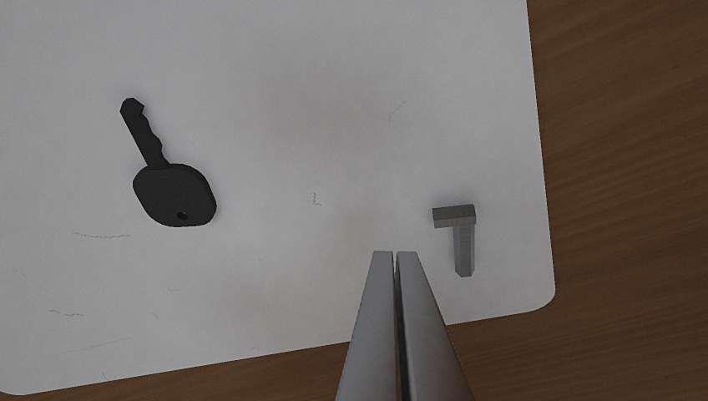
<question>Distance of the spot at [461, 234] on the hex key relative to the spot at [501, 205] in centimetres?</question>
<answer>1.8</answer>
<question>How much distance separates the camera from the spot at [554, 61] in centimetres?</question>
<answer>11.7</answer>
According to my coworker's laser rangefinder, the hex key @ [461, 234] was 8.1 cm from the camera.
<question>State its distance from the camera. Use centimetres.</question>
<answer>8.1</answer>
